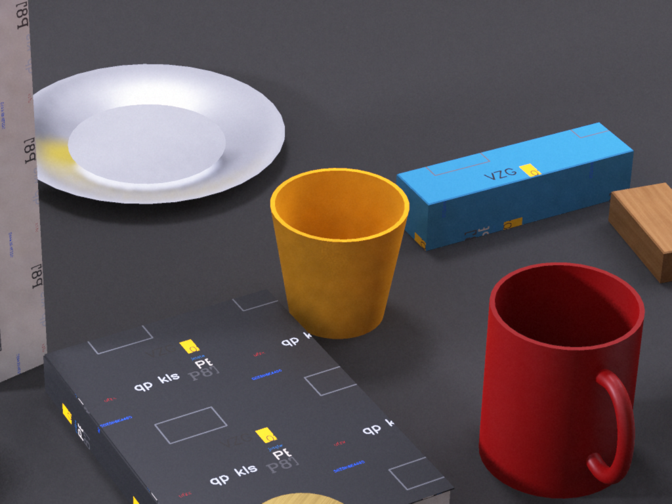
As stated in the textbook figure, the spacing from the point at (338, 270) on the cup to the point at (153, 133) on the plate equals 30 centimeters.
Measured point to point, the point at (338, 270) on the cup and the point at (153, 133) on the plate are 30 centimeters apart.
